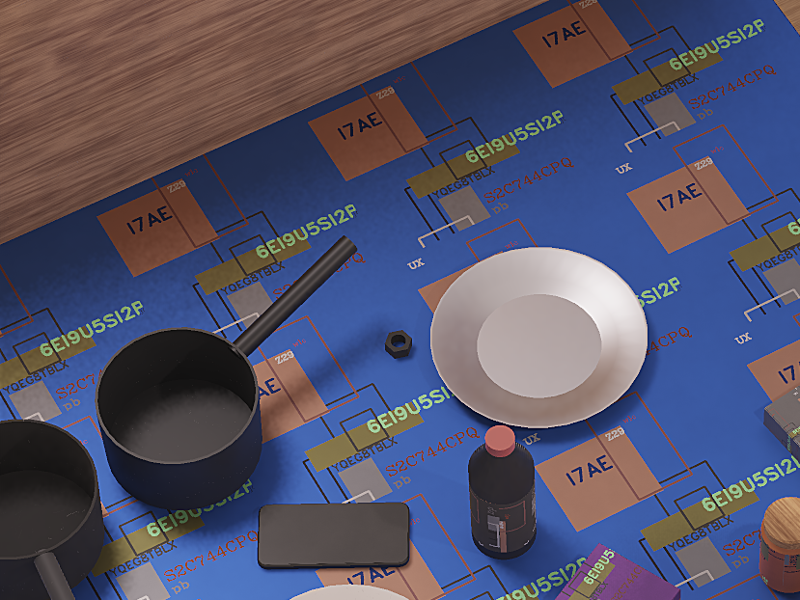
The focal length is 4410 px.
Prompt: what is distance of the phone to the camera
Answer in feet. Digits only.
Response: 15

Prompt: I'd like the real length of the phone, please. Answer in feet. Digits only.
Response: 0.5

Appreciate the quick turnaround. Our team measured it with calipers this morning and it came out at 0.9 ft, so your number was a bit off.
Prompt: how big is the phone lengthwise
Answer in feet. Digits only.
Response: 0.9

